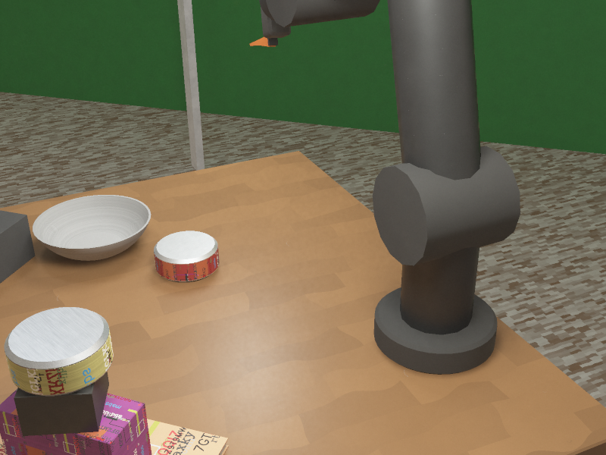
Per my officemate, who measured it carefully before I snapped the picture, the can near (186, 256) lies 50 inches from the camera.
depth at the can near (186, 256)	50 inches
